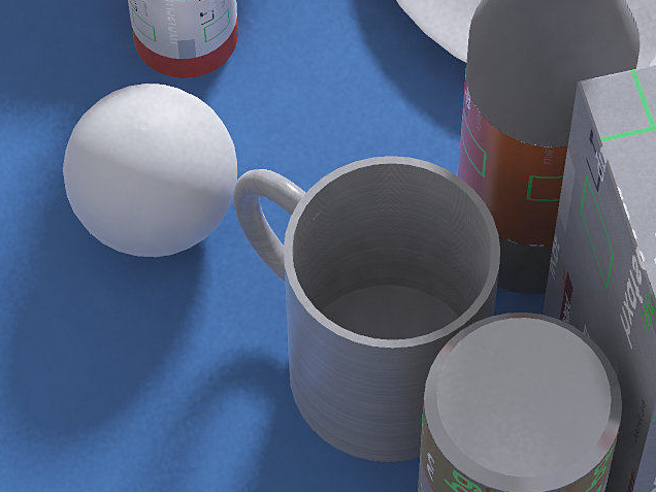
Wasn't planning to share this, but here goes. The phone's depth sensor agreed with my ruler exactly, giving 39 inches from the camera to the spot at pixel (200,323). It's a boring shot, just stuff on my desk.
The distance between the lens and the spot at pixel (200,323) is 39 inches.
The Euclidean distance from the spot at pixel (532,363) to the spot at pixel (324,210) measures 4 inches.
